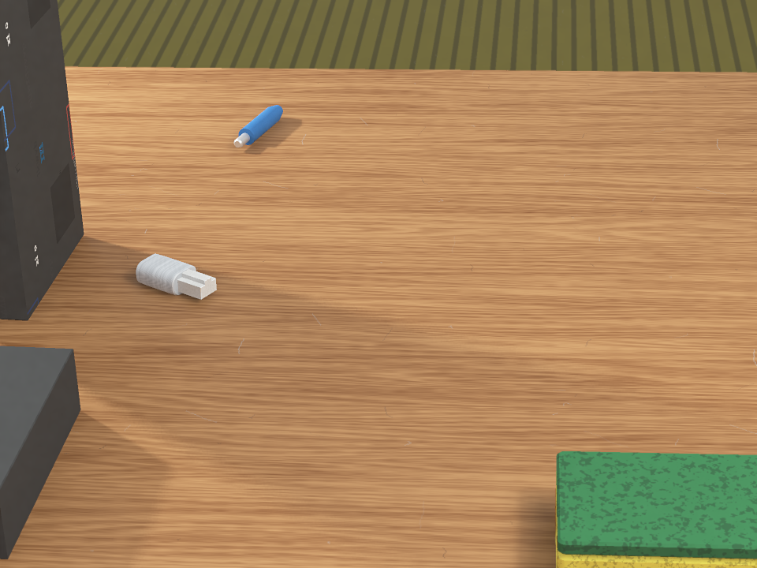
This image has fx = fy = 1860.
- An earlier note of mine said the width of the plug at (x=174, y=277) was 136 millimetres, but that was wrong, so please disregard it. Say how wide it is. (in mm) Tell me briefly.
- The plug at (x=174, y=277): about 18 millimetres.
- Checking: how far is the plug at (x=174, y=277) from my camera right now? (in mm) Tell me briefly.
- It's 900 millimetres away.
